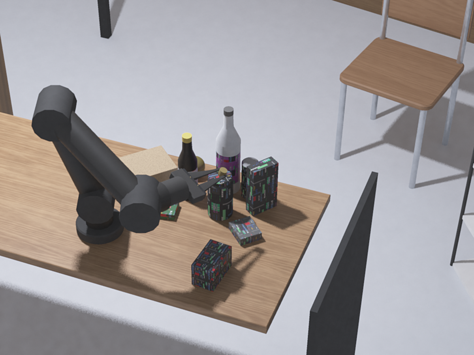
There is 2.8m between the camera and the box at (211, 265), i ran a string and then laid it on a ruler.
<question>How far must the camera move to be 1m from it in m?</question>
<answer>That comes to 1.8m.</answer>
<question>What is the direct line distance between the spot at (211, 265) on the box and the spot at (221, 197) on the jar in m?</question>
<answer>Straight line: 0.3m.</answer>
